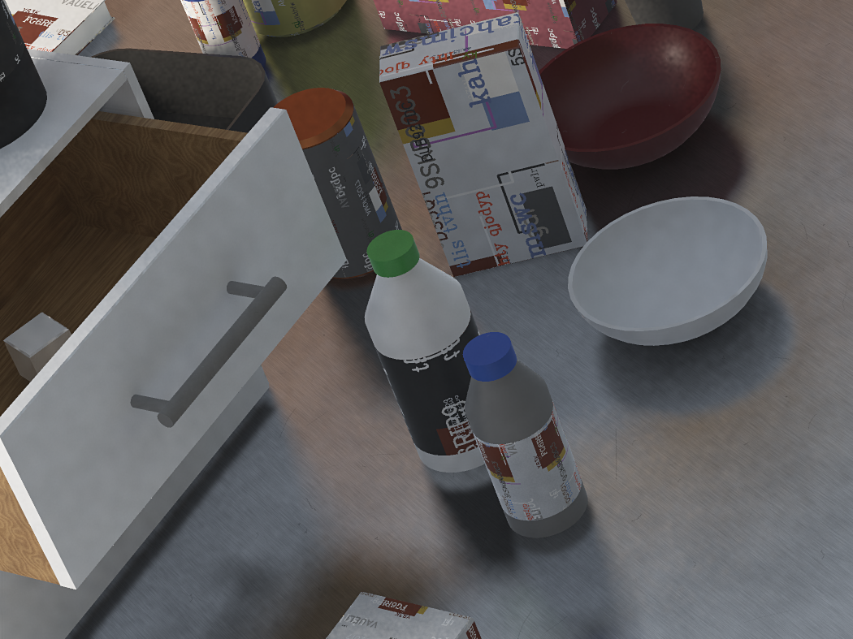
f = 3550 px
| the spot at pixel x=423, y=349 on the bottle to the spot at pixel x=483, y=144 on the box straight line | 0.7 ft. |
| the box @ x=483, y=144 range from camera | 7.7 ft. |
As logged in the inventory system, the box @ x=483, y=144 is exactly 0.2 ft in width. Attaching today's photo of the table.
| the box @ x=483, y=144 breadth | 0.2 ft. |
